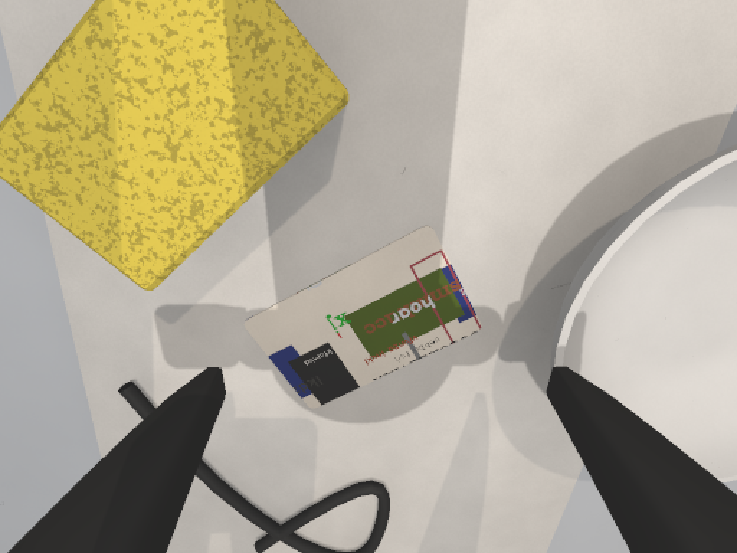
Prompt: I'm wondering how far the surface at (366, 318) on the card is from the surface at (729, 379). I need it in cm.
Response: 16.6

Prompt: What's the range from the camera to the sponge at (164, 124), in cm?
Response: 11.1

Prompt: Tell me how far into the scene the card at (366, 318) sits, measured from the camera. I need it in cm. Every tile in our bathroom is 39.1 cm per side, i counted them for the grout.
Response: 17.3

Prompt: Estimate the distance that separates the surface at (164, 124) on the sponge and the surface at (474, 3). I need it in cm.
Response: 9.9

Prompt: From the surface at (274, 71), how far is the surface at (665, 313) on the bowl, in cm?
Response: 17.8

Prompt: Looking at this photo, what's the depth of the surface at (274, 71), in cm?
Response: 10.7

